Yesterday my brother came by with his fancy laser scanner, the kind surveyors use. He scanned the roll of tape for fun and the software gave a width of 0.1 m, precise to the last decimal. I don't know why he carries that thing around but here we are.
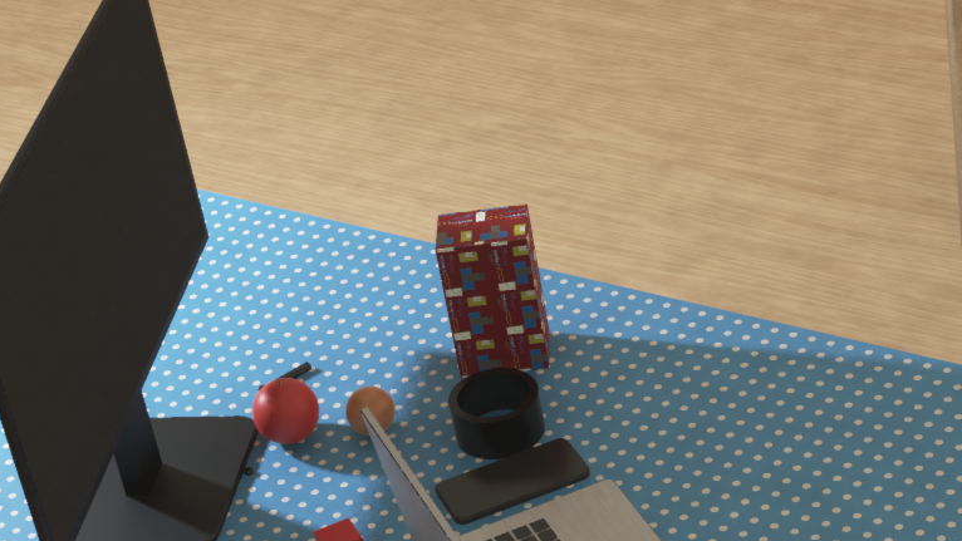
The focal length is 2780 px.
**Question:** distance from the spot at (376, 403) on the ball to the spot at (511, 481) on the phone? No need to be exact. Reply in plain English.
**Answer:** It comes to 0.2 m.

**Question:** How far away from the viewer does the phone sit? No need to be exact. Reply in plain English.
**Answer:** It's 3 m away.

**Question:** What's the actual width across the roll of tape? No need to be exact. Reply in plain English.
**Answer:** 0.1 m

